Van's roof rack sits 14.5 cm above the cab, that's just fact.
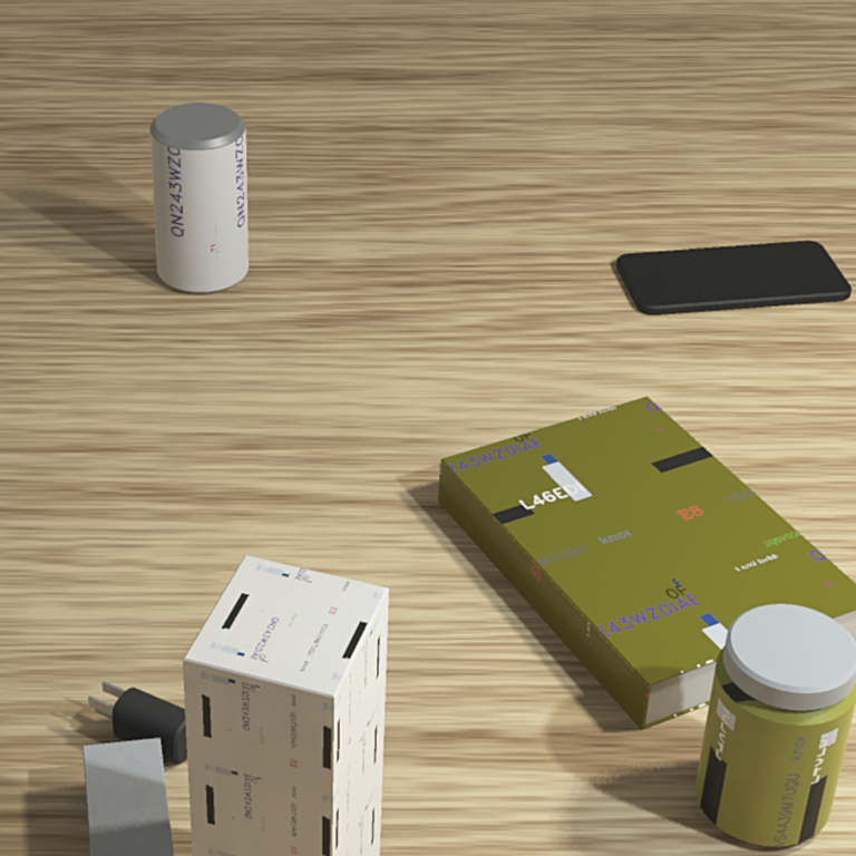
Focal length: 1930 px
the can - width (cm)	6.4
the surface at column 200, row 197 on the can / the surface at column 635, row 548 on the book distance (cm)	41.4
